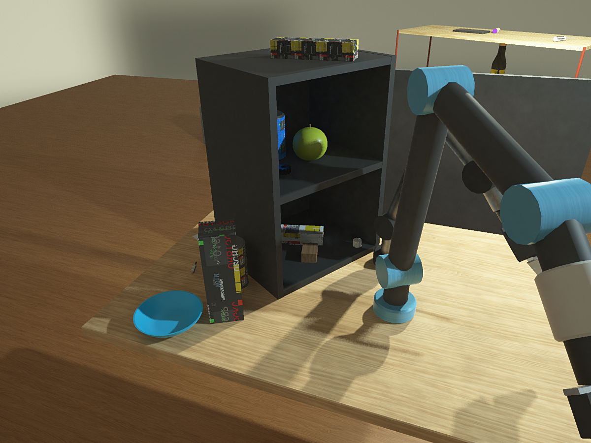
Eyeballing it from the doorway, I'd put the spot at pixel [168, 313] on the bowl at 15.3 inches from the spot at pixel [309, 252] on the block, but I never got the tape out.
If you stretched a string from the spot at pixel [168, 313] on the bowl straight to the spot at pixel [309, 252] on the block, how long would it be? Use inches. ~14.3 inches.
